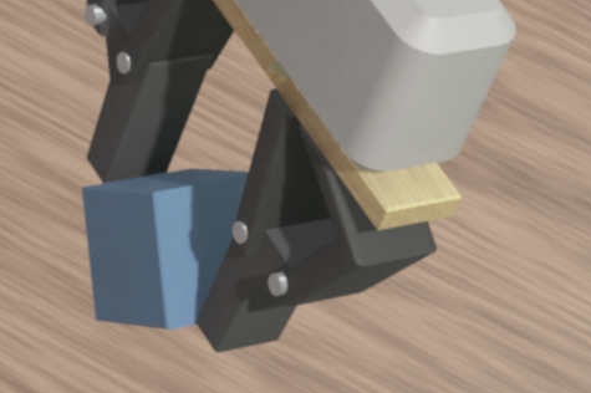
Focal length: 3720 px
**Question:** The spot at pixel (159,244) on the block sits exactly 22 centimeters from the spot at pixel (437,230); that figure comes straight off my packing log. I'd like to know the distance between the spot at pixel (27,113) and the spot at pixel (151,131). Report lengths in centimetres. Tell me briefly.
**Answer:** 20.5 cm

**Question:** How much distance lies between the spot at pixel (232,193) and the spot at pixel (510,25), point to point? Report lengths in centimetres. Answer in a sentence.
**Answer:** It comes to 8 cm.

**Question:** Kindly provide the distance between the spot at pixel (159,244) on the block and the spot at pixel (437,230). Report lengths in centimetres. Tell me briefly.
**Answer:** 22 cm

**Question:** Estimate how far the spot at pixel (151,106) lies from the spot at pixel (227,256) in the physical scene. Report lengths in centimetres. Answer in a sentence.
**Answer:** It comes to 3.4 cm.

